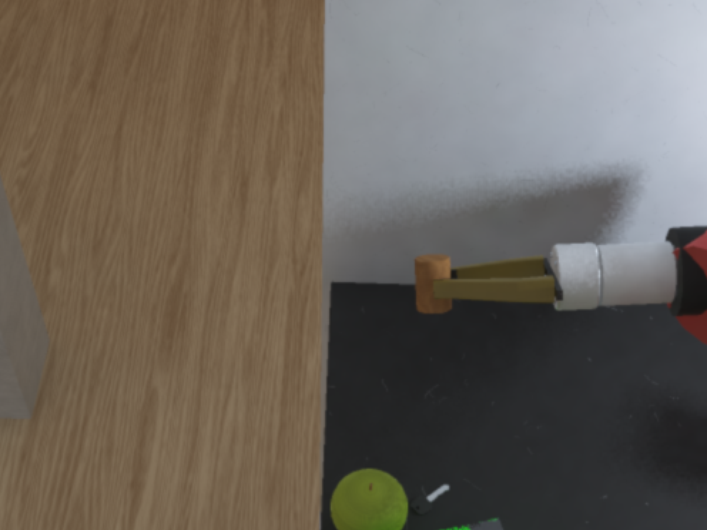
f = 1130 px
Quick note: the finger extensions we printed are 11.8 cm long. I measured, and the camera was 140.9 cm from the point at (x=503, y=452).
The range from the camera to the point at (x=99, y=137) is 316 cm.
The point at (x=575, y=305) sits 128.5 cm from the camera.
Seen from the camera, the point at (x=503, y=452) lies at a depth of 140.9 cm.
